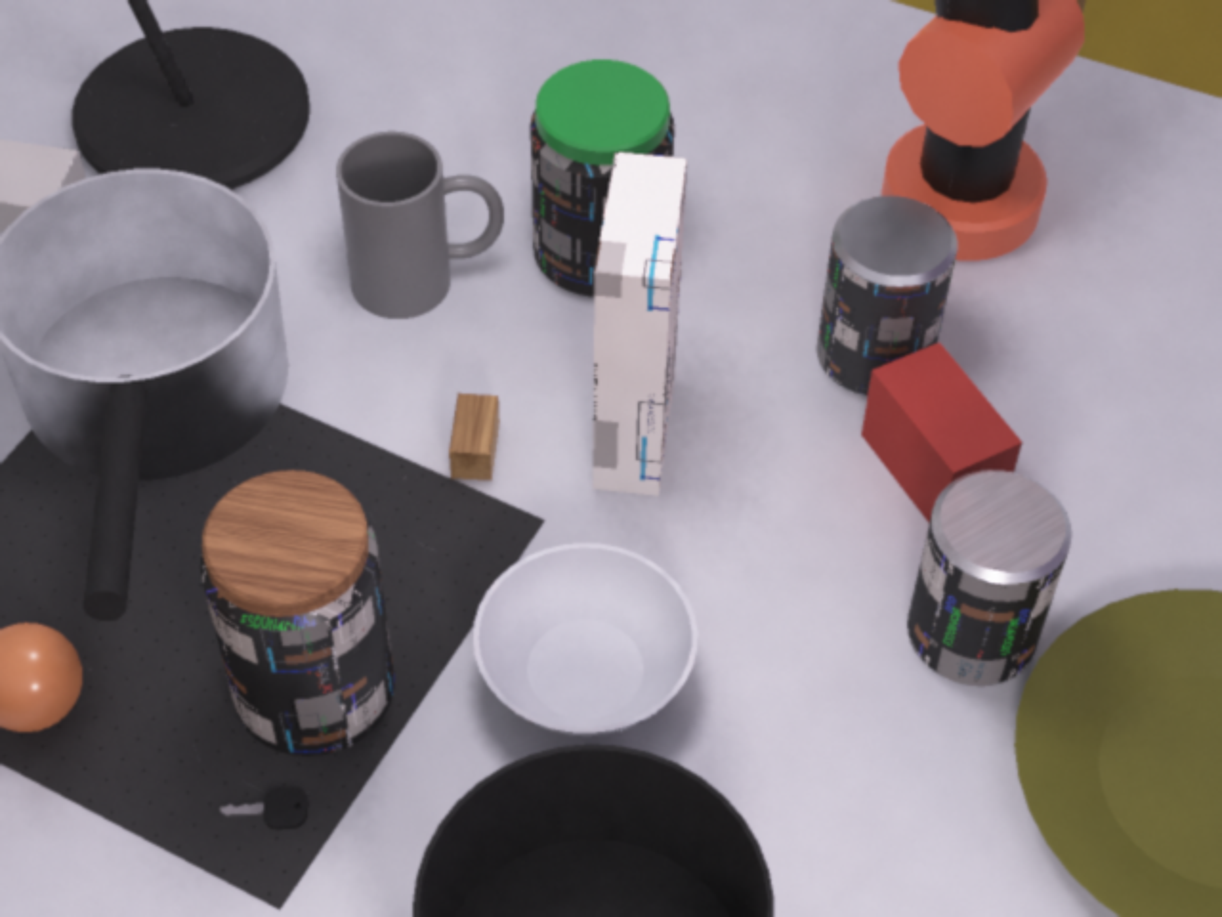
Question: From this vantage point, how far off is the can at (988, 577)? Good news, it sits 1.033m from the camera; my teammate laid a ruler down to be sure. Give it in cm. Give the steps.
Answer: Distance from the camera = 103.3 cm, as given
So the depth is 103.3 cm.
